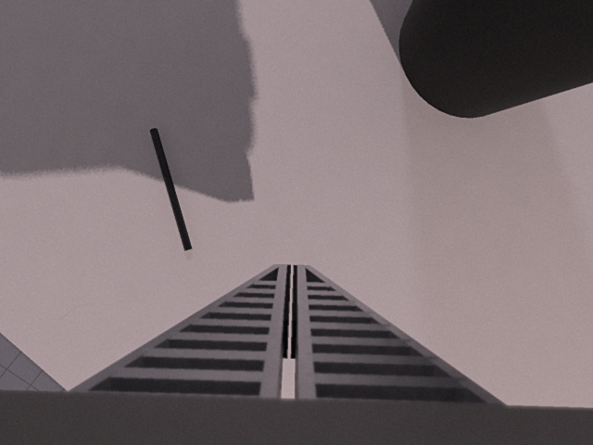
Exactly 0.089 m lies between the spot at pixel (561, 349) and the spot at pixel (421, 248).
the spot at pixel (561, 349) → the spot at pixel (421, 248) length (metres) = 0.089
